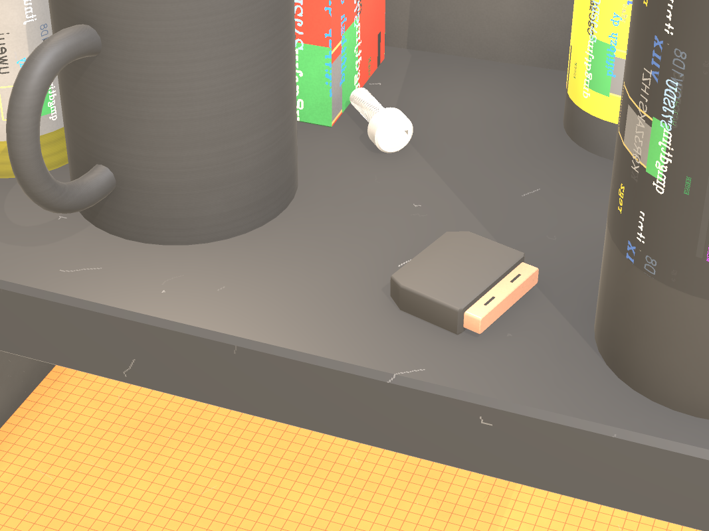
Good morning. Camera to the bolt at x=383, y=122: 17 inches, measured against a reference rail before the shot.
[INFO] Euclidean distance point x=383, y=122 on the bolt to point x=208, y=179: 2.6 inches
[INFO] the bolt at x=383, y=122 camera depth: 17 inches
